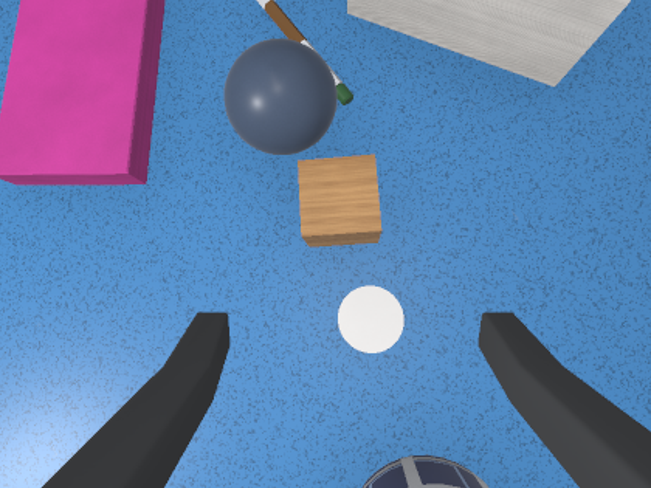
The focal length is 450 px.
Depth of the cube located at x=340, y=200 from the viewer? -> 20.4 centimeters.
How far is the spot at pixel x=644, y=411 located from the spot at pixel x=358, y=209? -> 16.1 centimeters.
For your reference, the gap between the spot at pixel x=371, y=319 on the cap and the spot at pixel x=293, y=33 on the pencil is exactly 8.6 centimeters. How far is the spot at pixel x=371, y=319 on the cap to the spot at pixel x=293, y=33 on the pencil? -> 8.6 centimeters.
